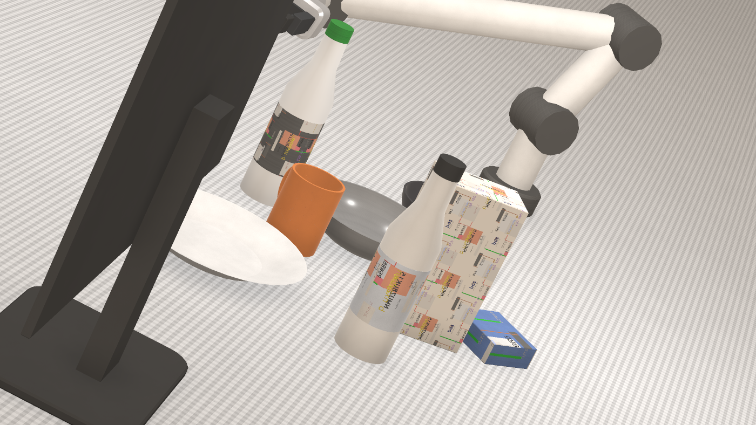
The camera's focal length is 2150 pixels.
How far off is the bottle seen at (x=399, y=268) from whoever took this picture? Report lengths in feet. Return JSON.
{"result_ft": 7.3}

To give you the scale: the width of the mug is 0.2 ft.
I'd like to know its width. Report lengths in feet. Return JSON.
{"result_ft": 0.2}

